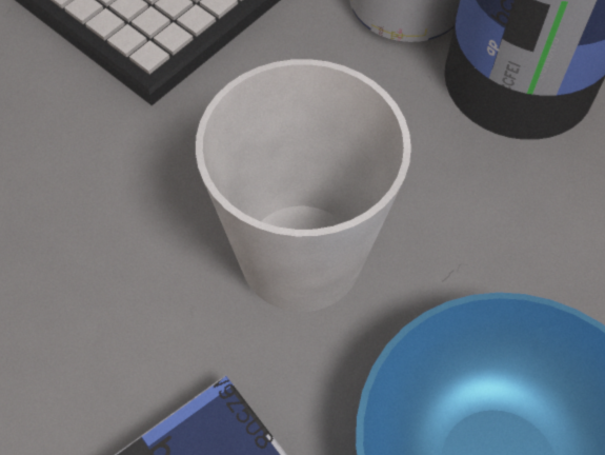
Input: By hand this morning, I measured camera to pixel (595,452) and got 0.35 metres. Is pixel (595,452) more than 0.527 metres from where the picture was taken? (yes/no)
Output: No
